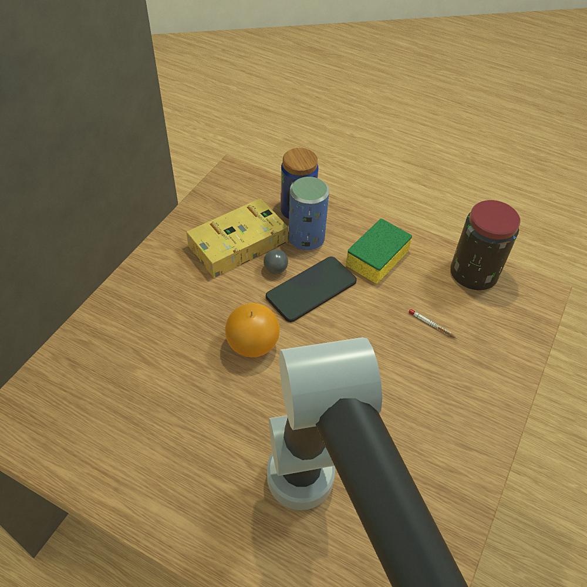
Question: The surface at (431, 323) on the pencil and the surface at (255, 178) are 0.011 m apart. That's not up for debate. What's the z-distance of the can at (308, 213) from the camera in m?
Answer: 1.05 m

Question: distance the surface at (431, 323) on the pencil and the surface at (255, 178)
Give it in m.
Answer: That 0.011 m doesn't fit this picture. I'd estimate 0.463 m.

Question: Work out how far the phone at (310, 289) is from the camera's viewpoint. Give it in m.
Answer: 1.061 m

